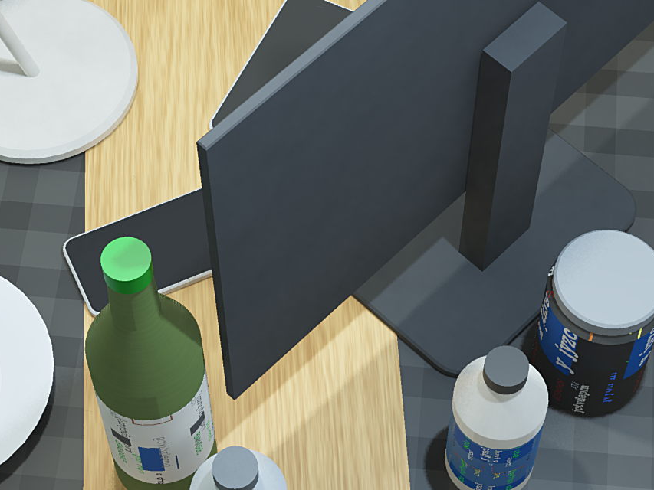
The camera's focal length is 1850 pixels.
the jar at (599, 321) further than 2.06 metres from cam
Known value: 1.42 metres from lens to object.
no

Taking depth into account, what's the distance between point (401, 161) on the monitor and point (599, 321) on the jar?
0.2 metres

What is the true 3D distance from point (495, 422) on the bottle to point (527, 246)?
0.26 metres

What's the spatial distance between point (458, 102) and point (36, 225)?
0.45 metres

